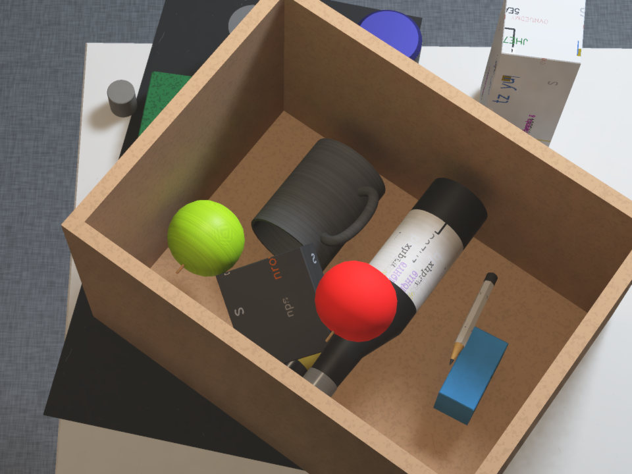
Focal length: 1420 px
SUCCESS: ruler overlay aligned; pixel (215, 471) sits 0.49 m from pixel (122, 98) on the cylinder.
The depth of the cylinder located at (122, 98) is 1.81 m.
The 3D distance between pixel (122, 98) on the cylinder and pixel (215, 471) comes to 0.49 m.
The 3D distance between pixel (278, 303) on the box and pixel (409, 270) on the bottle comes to 0.16 m.
